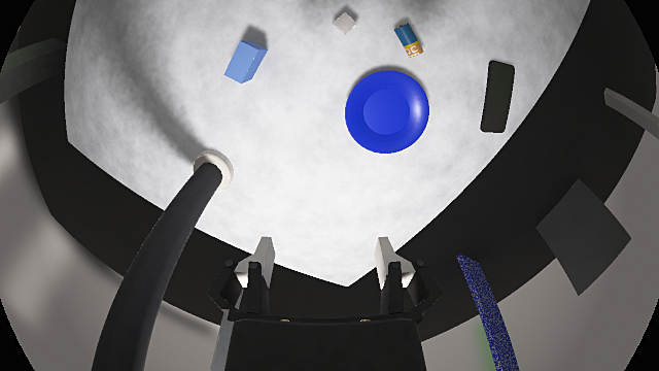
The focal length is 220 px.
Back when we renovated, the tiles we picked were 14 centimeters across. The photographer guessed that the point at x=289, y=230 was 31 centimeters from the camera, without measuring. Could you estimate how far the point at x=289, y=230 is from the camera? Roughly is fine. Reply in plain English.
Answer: Along the camera's viewing axis, the point at x=289, y=230 is 50 centimeters out.
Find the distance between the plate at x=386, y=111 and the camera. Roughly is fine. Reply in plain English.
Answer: The distance between the lens and the plate at x=386, y=111 is 34 centimeters.
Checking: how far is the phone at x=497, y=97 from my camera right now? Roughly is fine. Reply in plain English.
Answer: The phone at x=497, y=97 sits 30 centimeters from the camera.
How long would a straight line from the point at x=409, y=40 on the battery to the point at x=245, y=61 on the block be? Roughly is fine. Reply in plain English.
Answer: From the point at x=409, y=40 on the battery to the point at x=245, y=61 on the block it is 23 centimeters.
